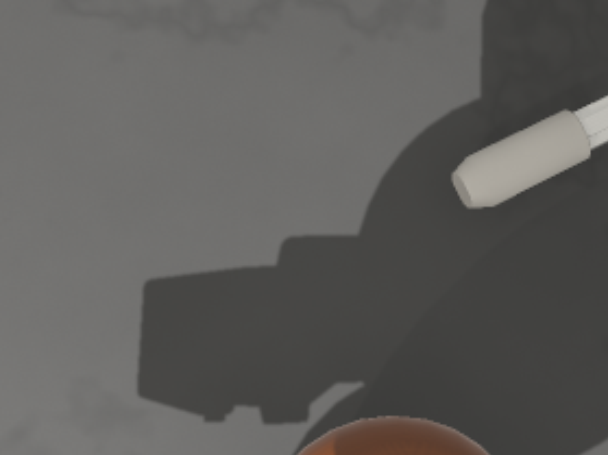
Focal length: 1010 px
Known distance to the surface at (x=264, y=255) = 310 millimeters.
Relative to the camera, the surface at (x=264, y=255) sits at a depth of 310 millimeters.
